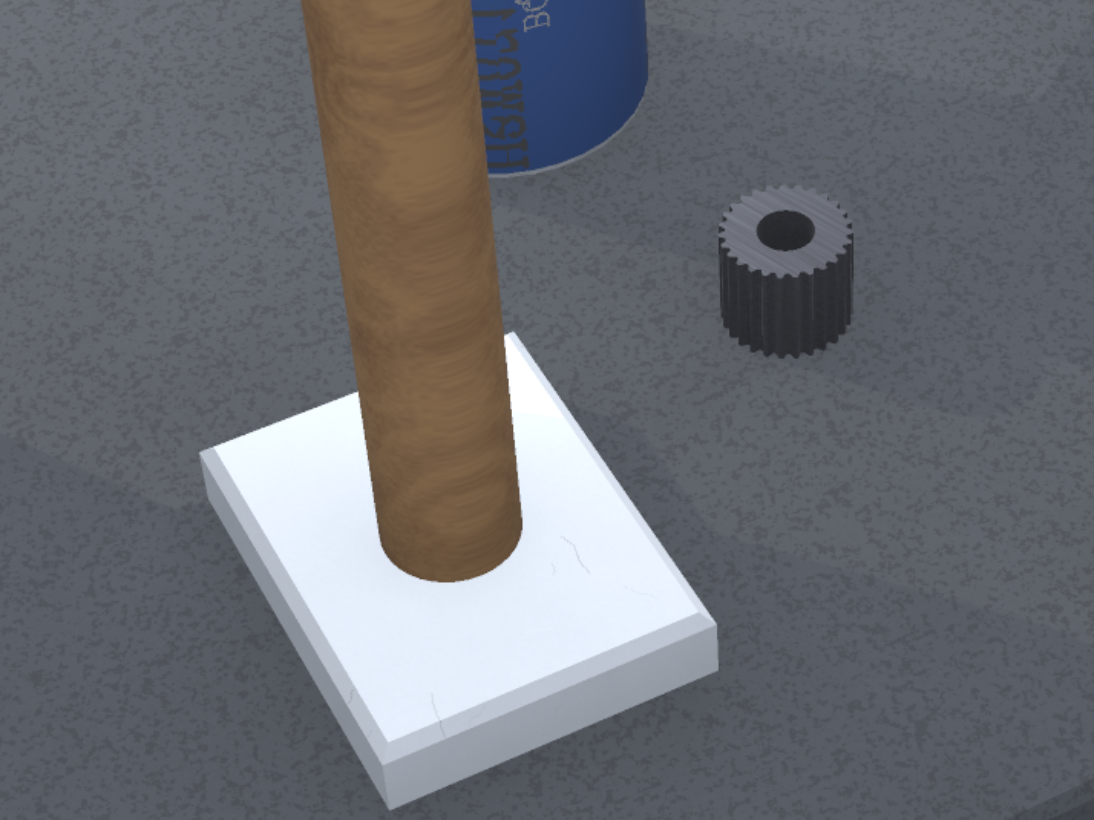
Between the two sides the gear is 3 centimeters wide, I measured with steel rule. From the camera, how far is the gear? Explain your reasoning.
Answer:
Real size = 3.0 cm, as given
Edges: (719, 271), (852, 271)
Size in pixels = 852 - 719 = 133 px
Focal length: about 3450 px
Depth = focal length * real size / size in pixels = 3450 * 3.0 / 133 = 77.8 cm
